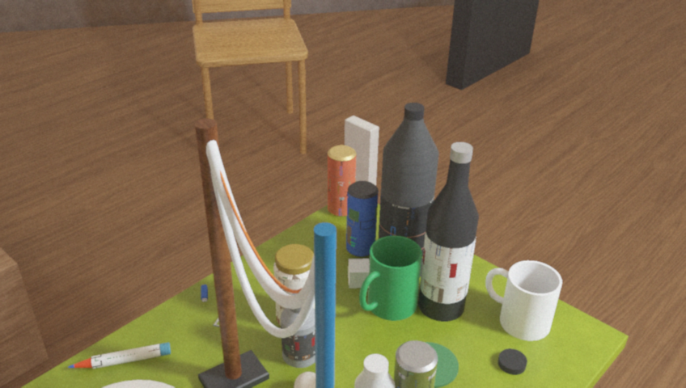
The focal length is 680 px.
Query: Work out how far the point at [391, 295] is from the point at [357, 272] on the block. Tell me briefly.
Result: Around 9.4 cm, point to point.
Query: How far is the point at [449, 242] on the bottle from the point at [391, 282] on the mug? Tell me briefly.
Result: 11.3 cm or so.
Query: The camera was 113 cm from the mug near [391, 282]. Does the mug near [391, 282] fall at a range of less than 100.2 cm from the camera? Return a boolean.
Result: false
